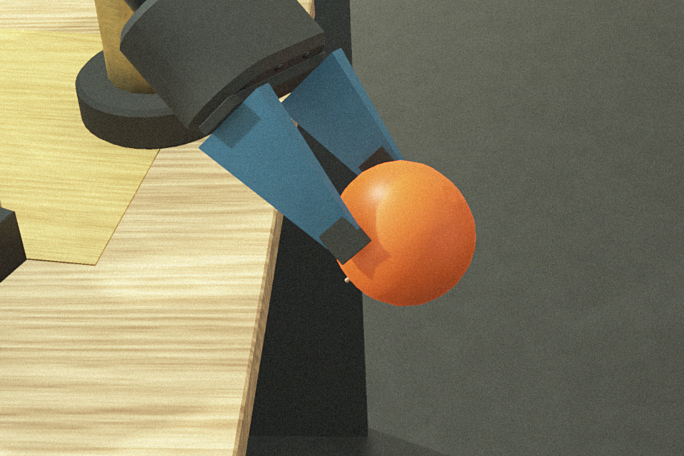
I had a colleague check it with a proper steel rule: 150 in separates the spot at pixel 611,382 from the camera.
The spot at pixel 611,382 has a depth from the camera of 150 in.
